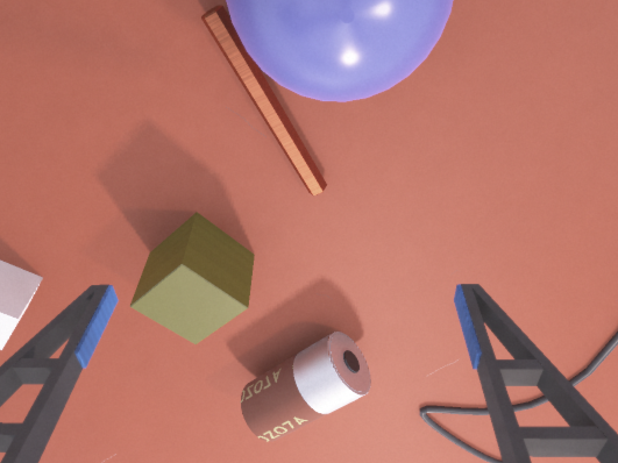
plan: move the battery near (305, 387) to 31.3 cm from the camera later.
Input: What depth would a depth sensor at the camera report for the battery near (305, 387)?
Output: The depth is 23 cm.
